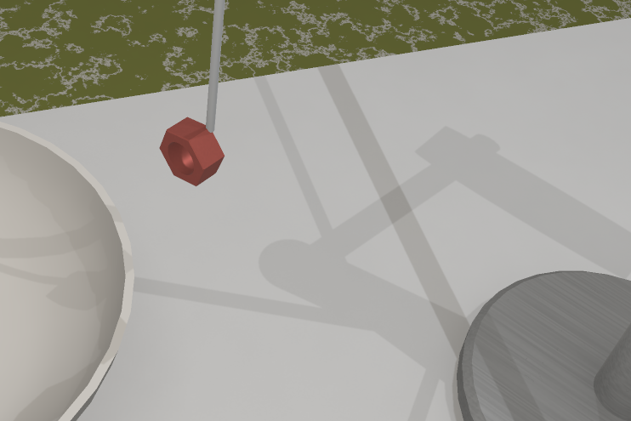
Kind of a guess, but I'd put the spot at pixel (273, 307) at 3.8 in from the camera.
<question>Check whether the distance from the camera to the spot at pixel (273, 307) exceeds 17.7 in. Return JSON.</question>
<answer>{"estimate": false}</answer>
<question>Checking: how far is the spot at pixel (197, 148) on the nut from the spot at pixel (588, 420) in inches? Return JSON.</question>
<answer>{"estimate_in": 7.1}</answer>
